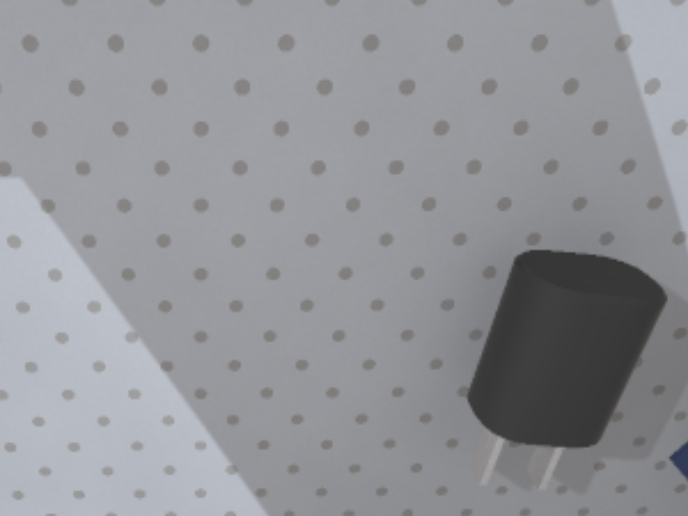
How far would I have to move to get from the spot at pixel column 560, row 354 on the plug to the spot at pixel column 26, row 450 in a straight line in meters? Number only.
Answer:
0.11
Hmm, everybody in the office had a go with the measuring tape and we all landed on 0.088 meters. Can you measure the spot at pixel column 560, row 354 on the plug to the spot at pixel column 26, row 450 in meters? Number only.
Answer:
0.088
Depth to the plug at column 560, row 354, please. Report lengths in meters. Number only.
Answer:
0.112
